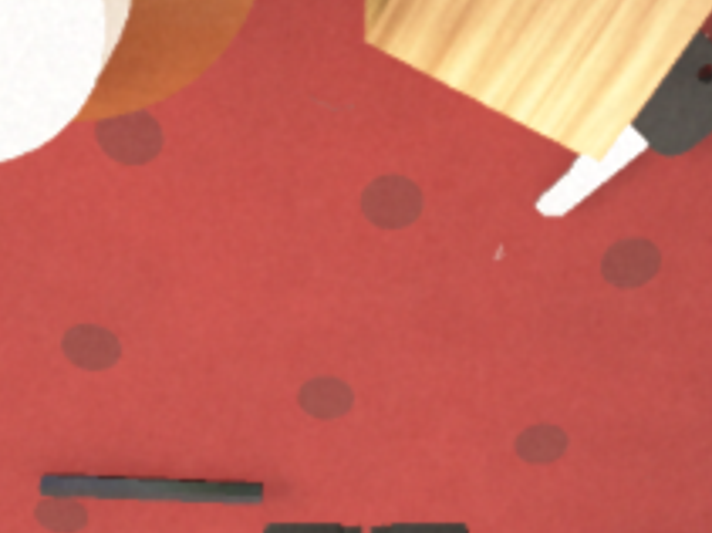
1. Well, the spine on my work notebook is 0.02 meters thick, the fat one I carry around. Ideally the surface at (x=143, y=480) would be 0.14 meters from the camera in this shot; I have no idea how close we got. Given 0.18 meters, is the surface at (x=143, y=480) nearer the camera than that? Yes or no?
No
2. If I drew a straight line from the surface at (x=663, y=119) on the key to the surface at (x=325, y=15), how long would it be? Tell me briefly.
Straight line: 0.07 meters.
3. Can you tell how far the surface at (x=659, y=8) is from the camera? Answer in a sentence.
I'd estimate 0.16 meters.
